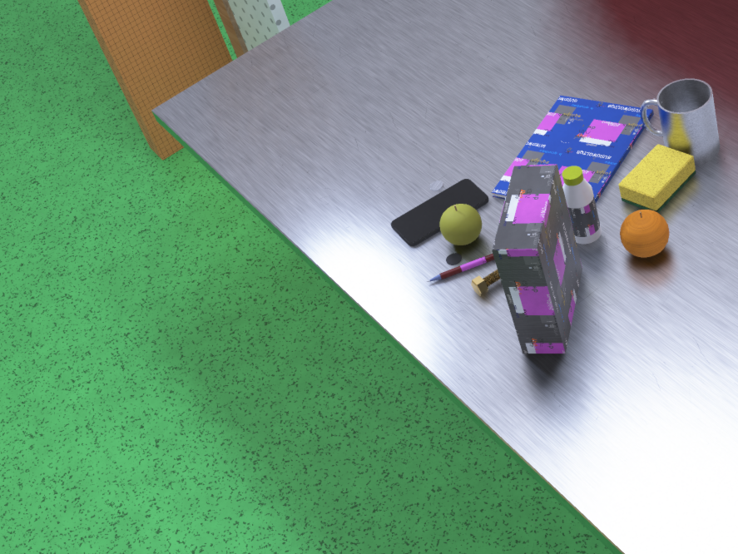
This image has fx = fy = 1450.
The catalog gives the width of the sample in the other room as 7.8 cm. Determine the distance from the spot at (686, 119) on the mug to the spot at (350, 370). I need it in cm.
118 cm.
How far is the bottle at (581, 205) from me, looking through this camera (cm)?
215 cm.
